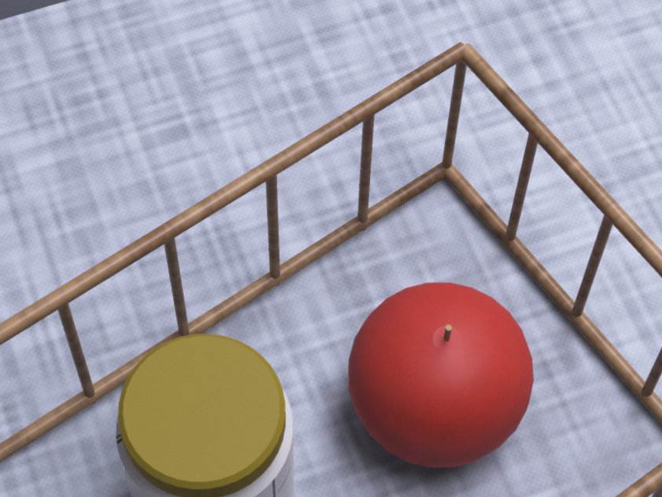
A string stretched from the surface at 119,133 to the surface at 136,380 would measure 20.3 cm.
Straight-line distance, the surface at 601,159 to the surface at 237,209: 17.3 cm.
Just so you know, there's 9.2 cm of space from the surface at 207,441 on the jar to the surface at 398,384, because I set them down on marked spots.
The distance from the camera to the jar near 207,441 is 58 cm.
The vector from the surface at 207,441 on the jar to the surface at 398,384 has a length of 9.2 cm.
